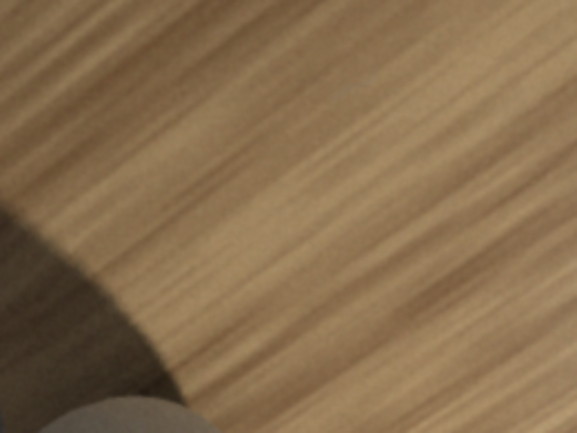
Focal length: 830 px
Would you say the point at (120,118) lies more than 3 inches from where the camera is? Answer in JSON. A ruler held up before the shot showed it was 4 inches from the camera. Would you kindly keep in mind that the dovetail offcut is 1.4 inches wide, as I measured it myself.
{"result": true}
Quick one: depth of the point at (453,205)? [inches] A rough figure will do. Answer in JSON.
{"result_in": 4}
